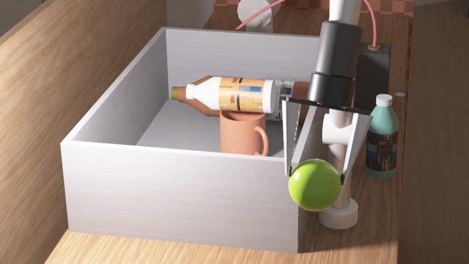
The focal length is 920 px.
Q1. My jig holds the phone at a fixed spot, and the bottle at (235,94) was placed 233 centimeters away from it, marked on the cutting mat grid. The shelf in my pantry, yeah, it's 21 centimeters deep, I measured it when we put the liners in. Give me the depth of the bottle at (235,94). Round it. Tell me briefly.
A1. The stated value is 233 centimeters.

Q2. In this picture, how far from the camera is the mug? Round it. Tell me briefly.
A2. The camera is 234 centimeters from the mug.

